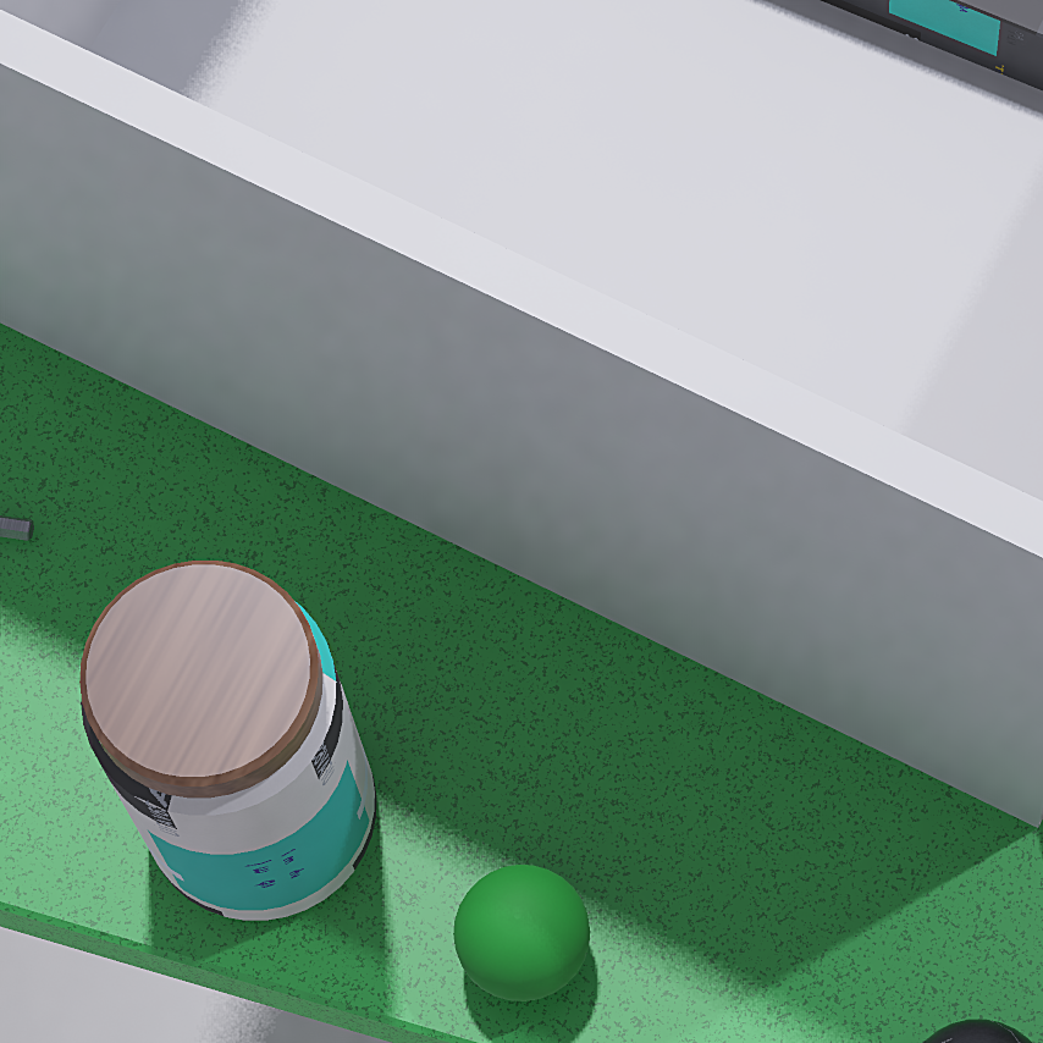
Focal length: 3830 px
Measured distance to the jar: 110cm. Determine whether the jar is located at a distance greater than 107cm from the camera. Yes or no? Yes
